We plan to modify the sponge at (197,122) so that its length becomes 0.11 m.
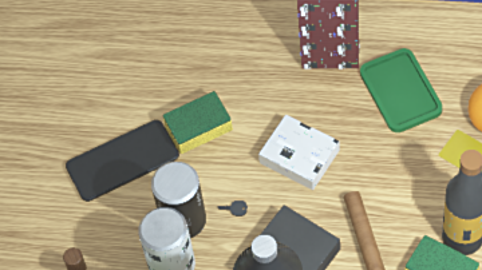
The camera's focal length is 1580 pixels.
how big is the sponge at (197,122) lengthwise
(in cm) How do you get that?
Distance ≈ 230.8 cm
Edge pixels: (170, 134), (225, 109)
Size in the image = √((225 − 170)² + (134 − 109)²) = 60 px
Actual size = distance × size in the image ÷ focal length = 230.8 × 60 ÷ 1580 = 8.8 cm
